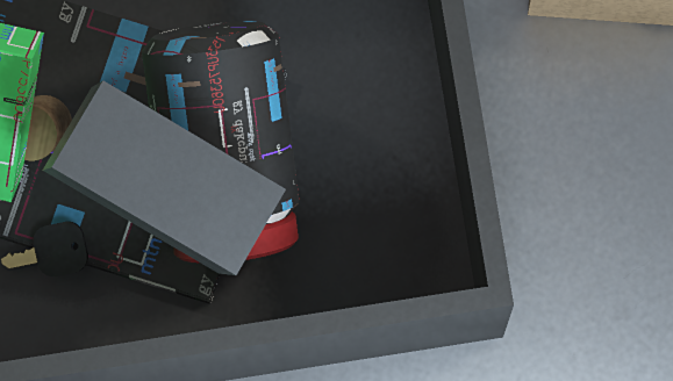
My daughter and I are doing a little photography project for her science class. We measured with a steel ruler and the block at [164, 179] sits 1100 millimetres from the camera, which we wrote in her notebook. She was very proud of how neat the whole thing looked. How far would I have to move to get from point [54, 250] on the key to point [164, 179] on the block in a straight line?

~137 millimetres

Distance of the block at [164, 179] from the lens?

1100 millimetres

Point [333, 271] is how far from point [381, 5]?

~135 millimetres

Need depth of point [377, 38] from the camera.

~1248 millimetres

